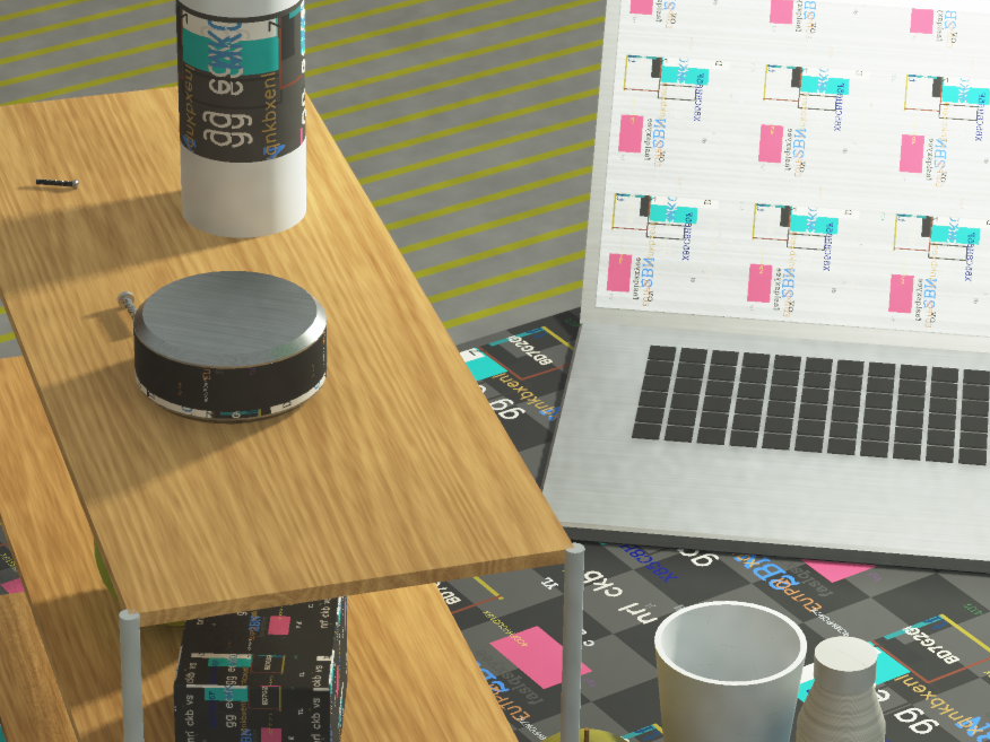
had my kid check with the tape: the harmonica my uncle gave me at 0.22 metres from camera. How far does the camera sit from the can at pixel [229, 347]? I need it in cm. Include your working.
True size ≈ 8.3 cm
Endpoints: (135, 347), (326, 347)
Size in the image = 326 - 135 = 191 px
Focal length ≈ 3880 px
Depth = focal length * true size / size in the image = 3880 * 8.3 / 191 = 168.6 cm
